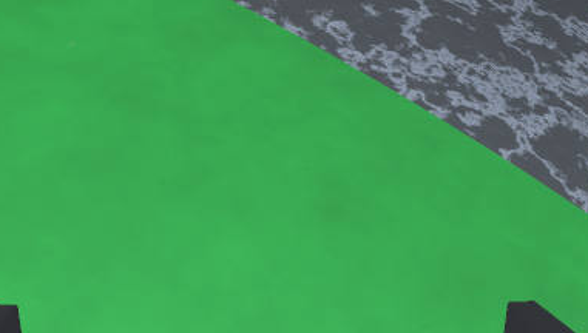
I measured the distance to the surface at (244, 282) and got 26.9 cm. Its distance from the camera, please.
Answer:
26.9 cm.
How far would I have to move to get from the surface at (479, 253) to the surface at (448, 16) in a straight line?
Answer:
219.1 cm.
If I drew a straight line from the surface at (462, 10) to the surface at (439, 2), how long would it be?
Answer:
9.5 cm.
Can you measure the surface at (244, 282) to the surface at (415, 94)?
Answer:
171.6 cm.
